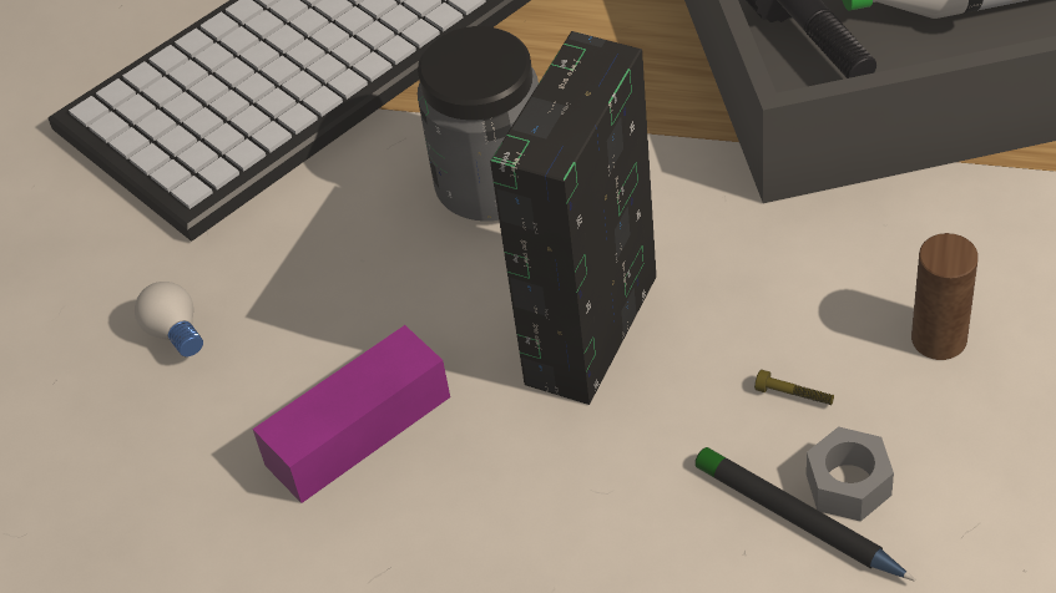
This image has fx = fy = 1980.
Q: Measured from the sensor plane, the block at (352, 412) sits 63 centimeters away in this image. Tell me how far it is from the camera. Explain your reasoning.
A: Depth ≈ 63.0 cm (from the question)
There's nothing to calculate: the depth is 63.0 cm.
